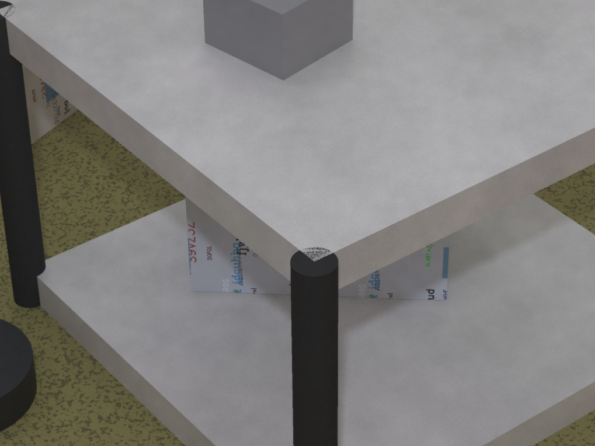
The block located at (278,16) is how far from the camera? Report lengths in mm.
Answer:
Roughly 728 millimetres.
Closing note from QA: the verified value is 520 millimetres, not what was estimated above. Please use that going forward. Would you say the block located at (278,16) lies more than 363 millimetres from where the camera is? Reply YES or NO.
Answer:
YES.
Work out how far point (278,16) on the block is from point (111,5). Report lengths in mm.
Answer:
Straight line: 71 millimetres.
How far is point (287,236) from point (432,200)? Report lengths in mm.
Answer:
It comes to 41 millimetres.
